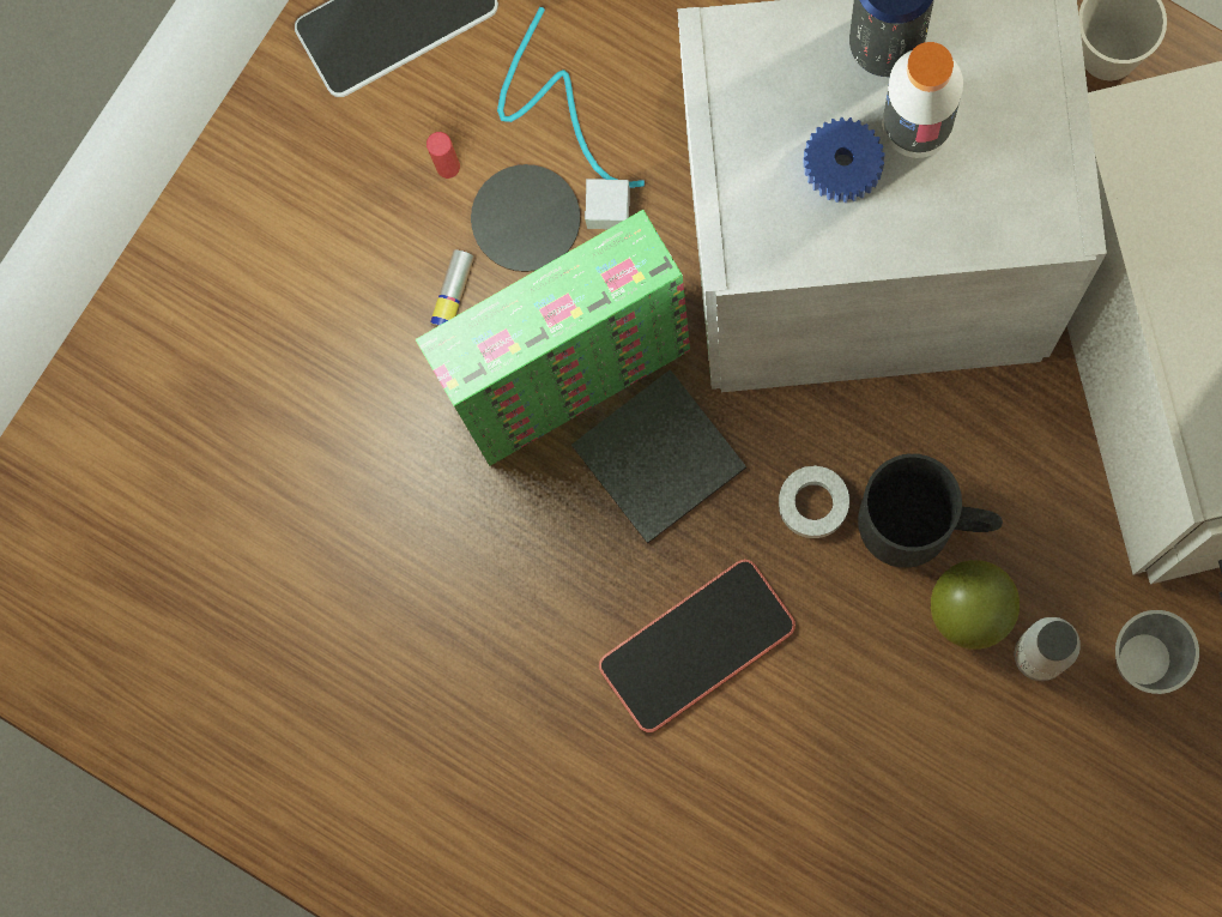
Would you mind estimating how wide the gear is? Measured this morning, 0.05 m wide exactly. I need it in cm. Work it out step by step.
Real size = 5.0 cm (as stated)
No estimate is needed, so the answer is 5.0 cm.
